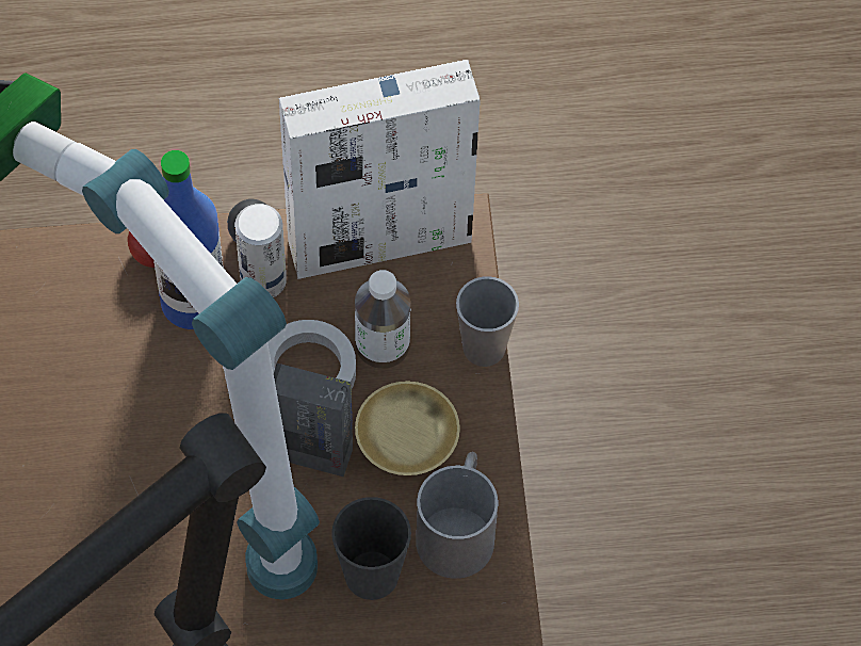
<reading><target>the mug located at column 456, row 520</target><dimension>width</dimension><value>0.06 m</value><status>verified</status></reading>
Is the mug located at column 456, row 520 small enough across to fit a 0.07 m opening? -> Yep.
